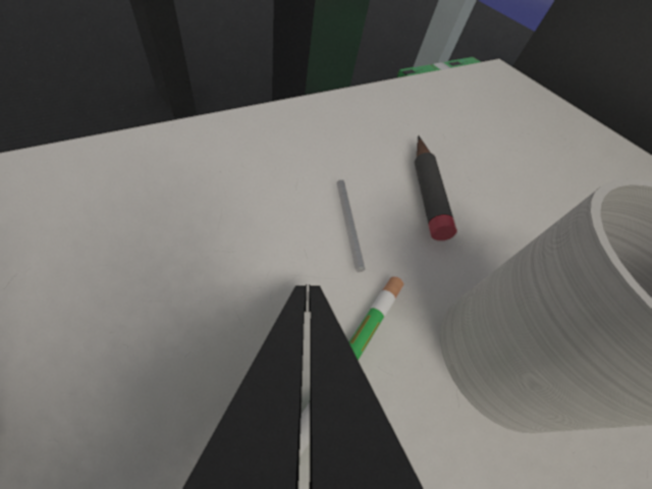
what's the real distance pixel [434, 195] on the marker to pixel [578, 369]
0.137 m.

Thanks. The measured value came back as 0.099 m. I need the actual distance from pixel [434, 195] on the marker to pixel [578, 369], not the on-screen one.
0.099 m.

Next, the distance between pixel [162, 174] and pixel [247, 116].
0.065 m.

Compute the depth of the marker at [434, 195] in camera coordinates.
0.153 m.

